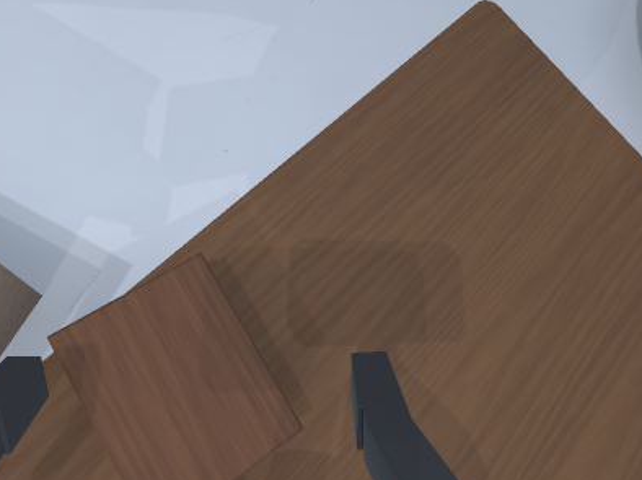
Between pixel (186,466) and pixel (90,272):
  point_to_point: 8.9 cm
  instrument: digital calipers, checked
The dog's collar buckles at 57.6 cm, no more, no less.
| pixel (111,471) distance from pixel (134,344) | 5.8 cm |
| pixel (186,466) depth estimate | 19 cm |
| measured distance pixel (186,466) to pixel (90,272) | 8.9 cm |
